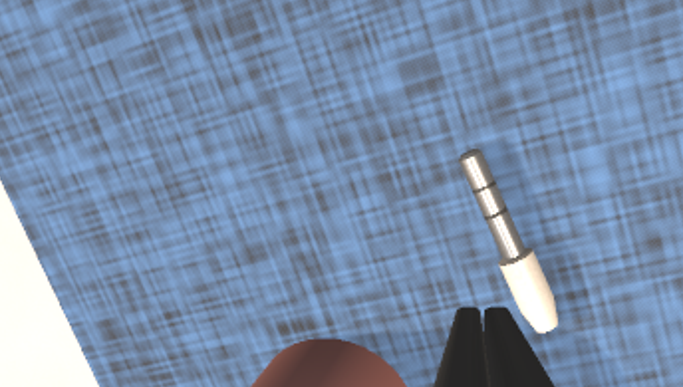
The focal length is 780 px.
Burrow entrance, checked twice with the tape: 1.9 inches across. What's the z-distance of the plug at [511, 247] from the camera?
I'd say 7.6 inches.

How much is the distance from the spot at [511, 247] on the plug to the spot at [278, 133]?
approx 2.7 inches

